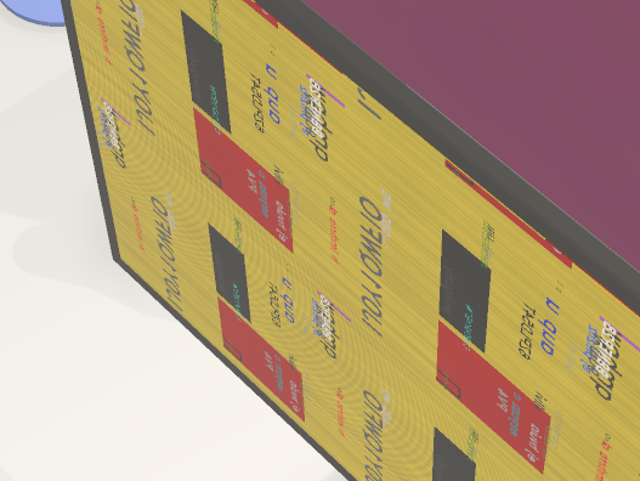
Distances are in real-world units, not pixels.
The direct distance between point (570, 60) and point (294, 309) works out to 7.6 inches.
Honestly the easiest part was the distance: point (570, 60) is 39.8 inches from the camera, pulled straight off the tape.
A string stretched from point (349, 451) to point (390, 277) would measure 7.4 inches.
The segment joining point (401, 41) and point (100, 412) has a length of 10.7 inches.
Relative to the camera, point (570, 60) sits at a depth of 39.8 inches.
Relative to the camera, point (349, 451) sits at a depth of 38.8 inches.
